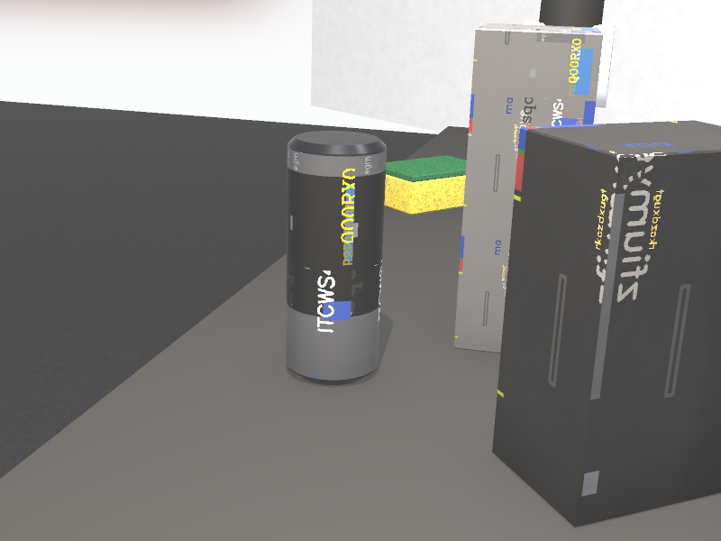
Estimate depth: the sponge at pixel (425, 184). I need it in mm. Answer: 870 mm or so.
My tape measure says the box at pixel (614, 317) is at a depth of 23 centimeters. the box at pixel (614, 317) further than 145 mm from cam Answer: yes
